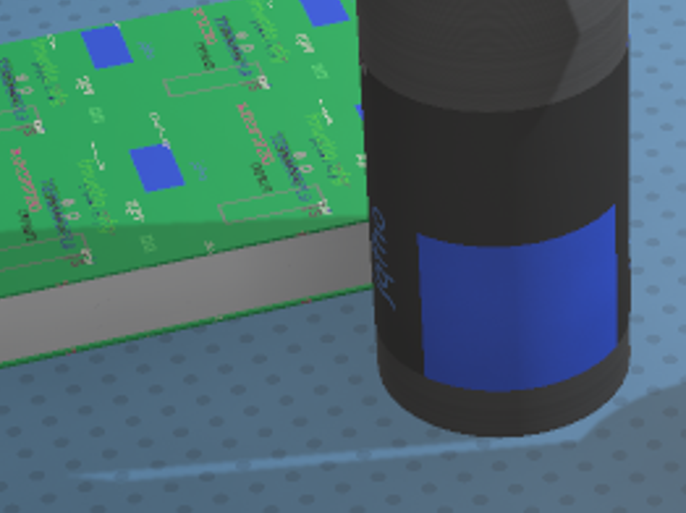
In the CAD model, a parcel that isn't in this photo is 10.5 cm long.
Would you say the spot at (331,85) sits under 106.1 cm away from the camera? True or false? True.
